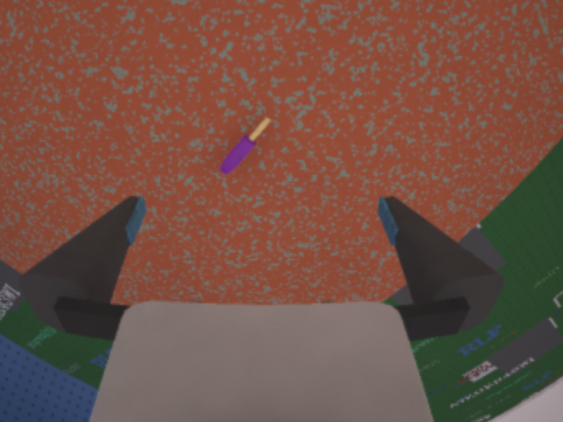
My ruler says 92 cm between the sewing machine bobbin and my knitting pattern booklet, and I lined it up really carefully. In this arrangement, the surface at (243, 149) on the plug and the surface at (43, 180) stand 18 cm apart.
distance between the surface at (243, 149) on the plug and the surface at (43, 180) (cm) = 18
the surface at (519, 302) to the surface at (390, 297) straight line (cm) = 20.5
